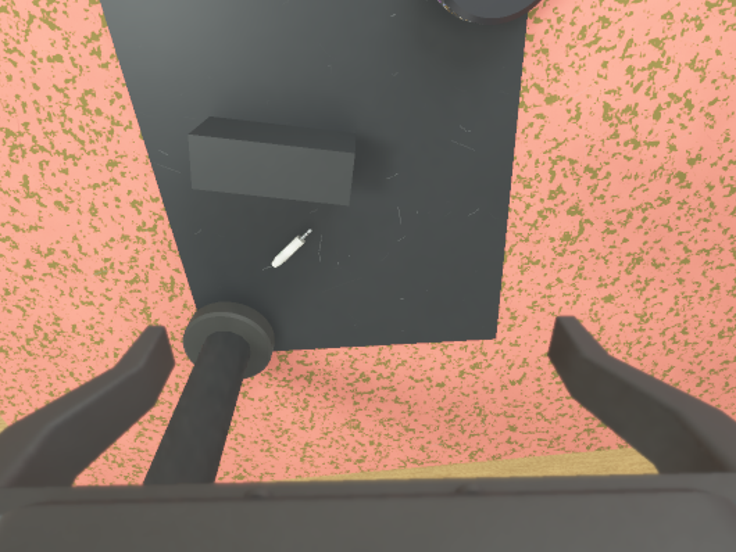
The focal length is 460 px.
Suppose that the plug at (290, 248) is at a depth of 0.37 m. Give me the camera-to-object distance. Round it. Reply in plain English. The distance between the lens and the plug at (290, 248) is 0.37 m.
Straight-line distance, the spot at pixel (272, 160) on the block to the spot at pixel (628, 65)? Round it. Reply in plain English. The vector from the spot at pixel (272, 160) on the block to the spot at pixel (628, 65) has a length of 0.25 m.
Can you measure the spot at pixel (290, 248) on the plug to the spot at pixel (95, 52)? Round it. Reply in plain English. Between the spot at pixel (290, 248) on the plug and the spot at pixel (95, 52), the distance is 0.19 m.
